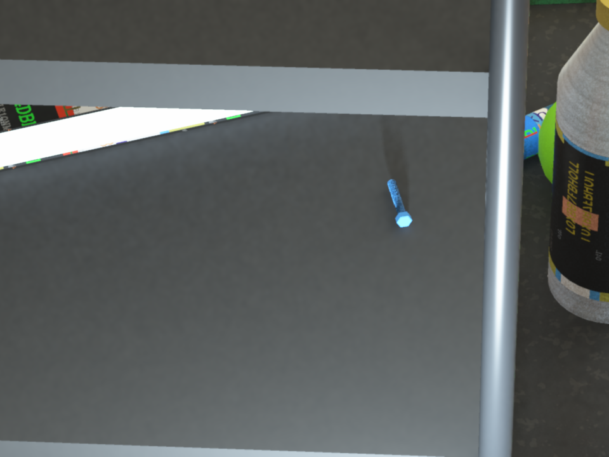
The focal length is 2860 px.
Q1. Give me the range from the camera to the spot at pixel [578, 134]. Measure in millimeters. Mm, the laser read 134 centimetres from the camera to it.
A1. 1340

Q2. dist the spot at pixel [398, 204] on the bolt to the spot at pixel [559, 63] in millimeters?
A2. 591

